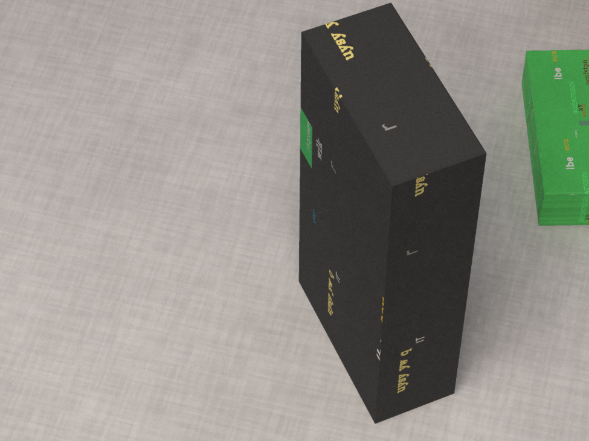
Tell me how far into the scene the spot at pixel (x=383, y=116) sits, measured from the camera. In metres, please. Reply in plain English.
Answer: Measured from the camera, the spot at pixel (x=383, y=116) is 0.74 m away.
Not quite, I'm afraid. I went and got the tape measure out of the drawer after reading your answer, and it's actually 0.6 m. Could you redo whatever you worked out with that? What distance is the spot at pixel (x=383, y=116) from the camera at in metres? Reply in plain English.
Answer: The camera sees the spot at pixel (x=383, y=116) at a depth of 0.6 m.
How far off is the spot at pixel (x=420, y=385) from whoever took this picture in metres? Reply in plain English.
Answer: The camera is separated from the spot at pixel (x=420, y=385) by 0.69 m.
